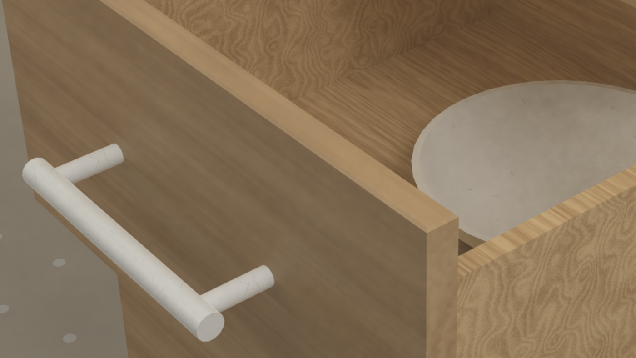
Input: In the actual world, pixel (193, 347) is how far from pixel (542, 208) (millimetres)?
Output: Estimated: 165 mm.
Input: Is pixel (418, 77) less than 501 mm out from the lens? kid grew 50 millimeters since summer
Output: Nope
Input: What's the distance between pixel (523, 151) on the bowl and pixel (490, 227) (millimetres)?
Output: Approximately 53 mm.
